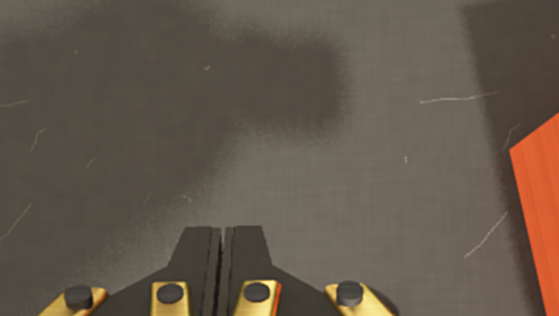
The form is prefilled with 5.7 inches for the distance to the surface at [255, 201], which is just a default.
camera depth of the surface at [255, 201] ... 9.9 inches.
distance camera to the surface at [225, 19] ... 10.5 inches.
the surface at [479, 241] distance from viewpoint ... 9.3 inches.
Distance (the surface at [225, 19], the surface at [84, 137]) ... 3.1 inches.
